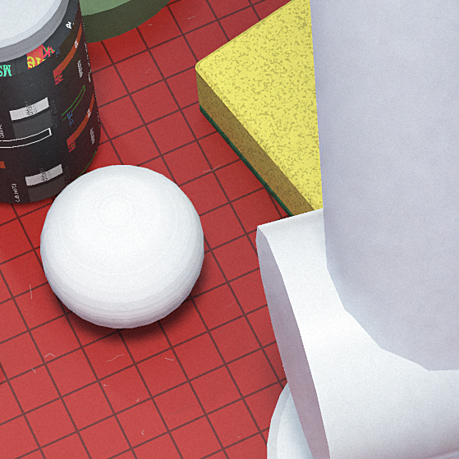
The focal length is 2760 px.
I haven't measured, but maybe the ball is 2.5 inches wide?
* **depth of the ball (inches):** 42.9
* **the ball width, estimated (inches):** 2.6
